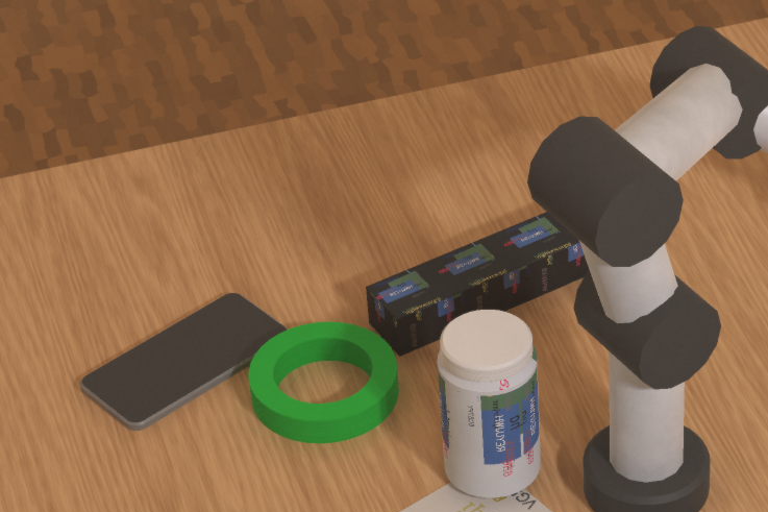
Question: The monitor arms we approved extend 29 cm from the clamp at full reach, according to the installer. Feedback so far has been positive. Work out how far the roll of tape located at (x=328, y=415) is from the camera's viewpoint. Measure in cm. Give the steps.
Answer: Real size ≈ 11.1 cm
Endpoints: (250, 388), (397, 377)
Size in the image = √((397 − 250)² + (388 − 377)²) = 147 px
Focal length ≈ 2660 px
Distance from the camera = focal length × real size ÷ size in the image = 2660 × 11.1 ÷ 147 = 200.9 cm
